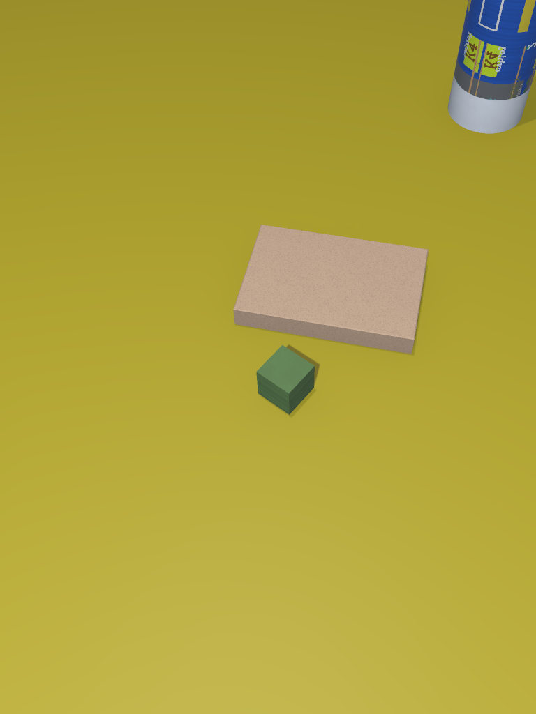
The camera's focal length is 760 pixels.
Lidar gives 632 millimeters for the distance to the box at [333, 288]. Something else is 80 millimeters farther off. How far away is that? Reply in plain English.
That comes to 712 millimeters.
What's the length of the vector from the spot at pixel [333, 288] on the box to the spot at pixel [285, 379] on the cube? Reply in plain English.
Straight line: 105 millimeters.
